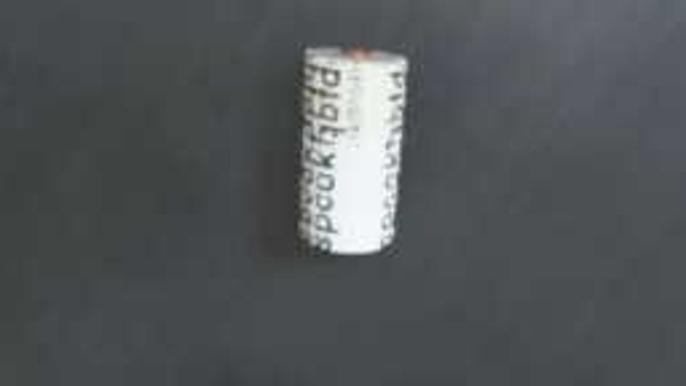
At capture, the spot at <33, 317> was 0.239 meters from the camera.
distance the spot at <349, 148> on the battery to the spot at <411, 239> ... 0.047 meters
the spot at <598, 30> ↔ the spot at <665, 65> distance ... 0.022 meters
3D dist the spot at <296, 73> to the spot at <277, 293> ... 0.068 meters
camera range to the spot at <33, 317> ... 0.239 meters
